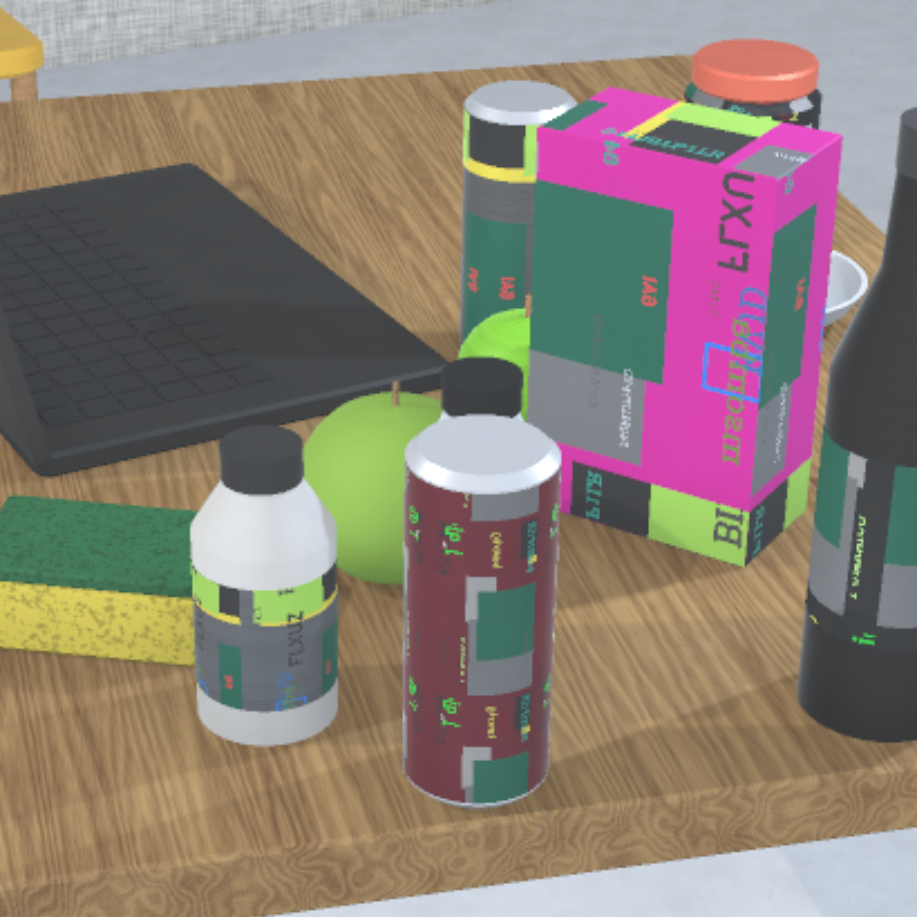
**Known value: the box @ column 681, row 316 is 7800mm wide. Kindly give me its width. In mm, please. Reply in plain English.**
It looks closer to 122mm, so I'd double-check that 7800mm.

